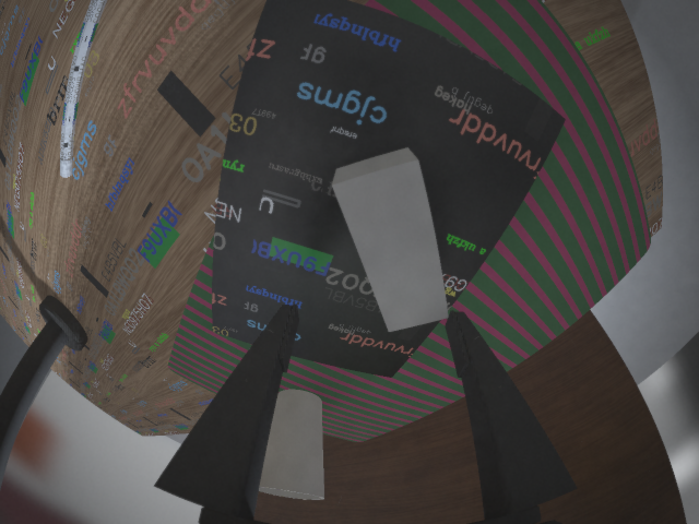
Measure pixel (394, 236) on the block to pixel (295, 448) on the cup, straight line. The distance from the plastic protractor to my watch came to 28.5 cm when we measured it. 19.9 cm.
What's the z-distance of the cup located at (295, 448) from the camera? 19.2 cm.
